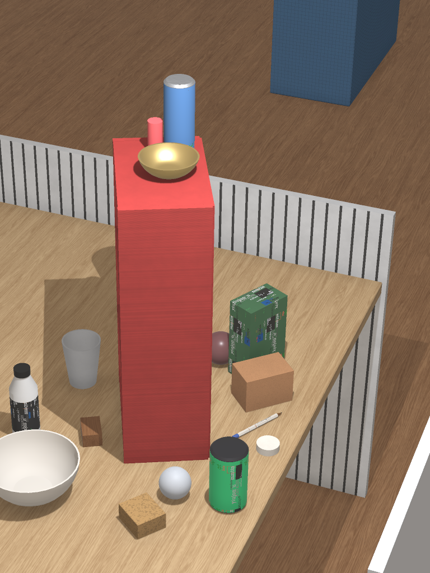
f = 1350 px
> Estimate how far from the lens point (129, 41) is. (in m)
The distance between the lens and point (129, 41) is 5.68 m.
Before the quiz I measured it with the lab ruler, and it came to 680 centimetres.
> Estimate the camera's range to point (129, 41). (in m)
In camera coordinates, point (129, 41) has a depth of 6.8 m.
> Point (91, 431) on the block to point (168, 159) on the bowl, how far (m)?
Between point (91, 431) on the block and point (168, 159) on the bowl, the distance is 0.64 m.
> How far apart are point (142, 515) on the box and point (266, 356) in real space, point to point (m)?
The straight-line distance between point (142, 515) on the box and point (266, 356) is 0.56 m.
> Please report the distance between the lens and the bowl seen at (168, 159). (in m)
In camera coordinates, the bowl seen at (168, 159) has a depth of 2.74 m.
